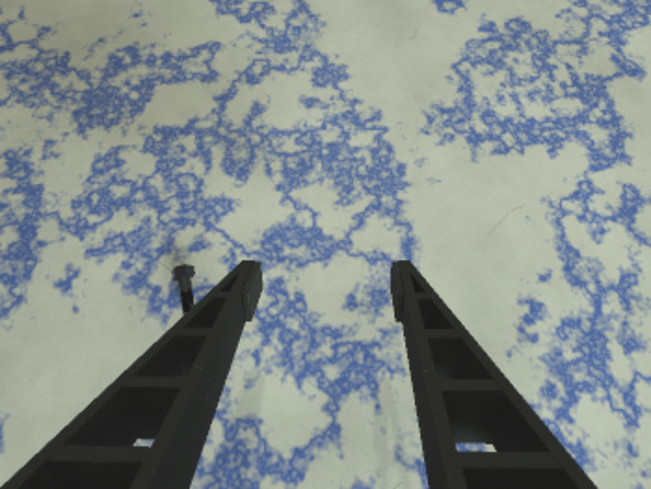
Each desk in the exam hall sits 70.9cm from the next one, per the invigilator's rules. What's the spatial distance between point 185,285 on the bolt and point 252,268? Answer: 6.4cm
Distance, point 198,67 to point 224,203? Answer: 9.5cm
